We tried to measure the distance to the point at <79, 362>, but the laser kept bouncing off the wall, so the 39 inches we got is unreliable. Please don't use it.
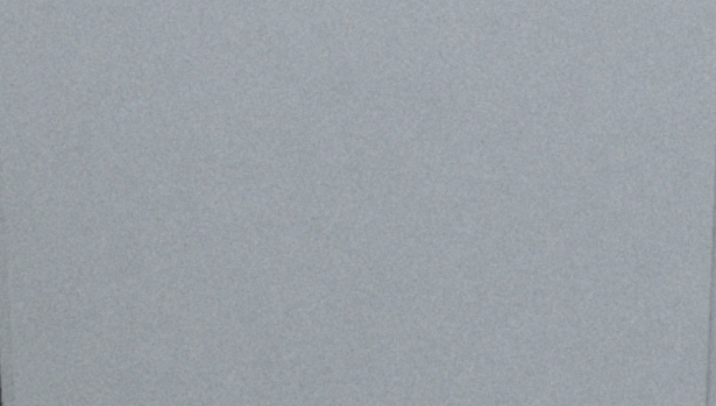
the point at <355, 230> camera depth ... 49 inches
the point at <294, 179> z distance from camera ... 49 inches
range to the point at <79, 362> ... 51 inches
